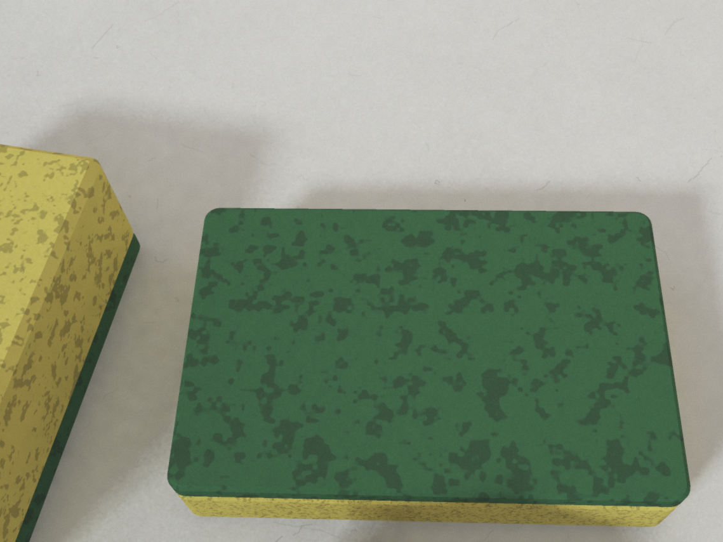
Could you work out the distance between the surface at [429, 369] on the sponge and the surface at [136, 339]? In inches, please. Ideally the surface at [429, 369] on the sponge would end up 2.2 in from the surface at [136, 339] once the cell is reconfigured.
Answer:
3.2
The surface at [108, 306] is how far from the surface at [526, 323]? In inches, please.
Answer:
4.2
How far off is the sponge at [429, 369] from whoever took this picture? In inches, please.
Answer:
7.7
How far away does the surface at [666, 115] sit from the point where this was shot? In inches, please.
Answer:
10.2
